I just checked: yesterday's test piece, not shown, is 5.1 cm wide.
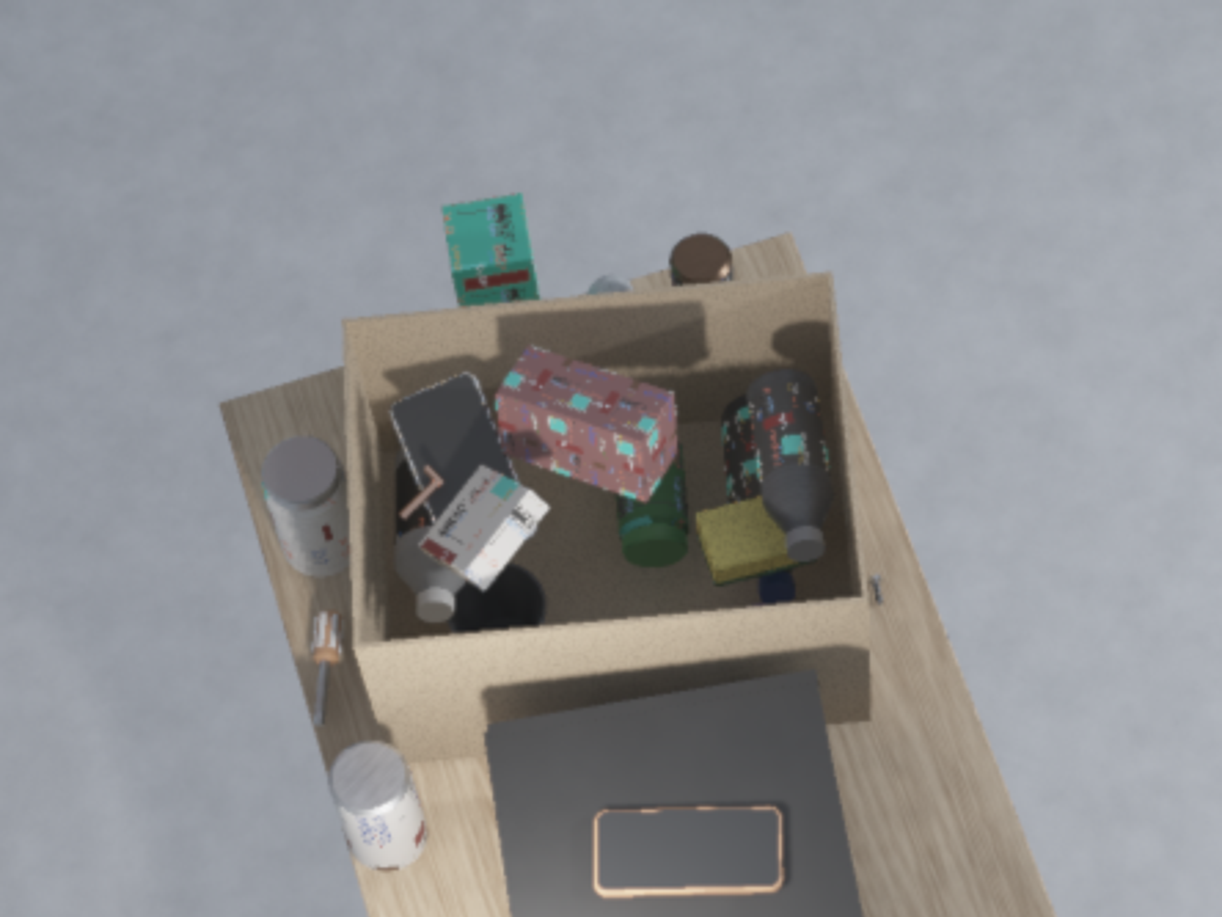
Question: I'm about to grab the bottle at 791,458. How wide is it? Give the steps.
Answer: Distance ≈ 285.4 cm
Endpoints: (758, 470), (826, 460)
Size in pixels = √((826 - 758)² + (470 - 460)²) = 69 px
Focal length ≈ 3560 px
Physical size = distance · size in pixels / focal length = 285.4 · 69 / 3560 = 5.5 cm
